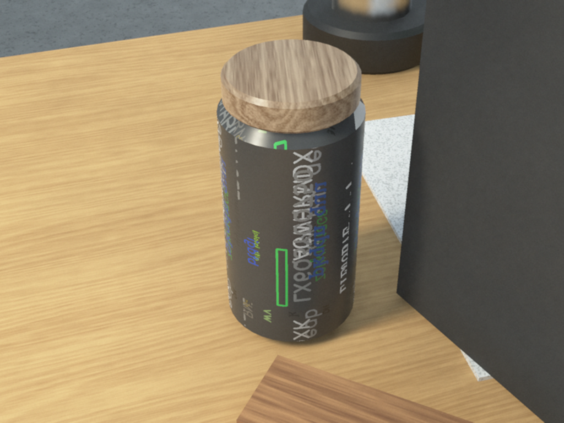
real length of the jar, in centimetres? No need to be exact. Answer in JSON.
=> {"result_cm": 15}
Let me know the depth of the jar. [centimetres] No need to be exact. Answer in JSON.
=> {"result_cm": 36}
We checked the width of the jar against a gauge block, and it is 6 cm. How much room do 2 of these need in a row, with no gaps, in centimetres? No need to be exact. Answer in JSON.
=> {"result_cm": 12}
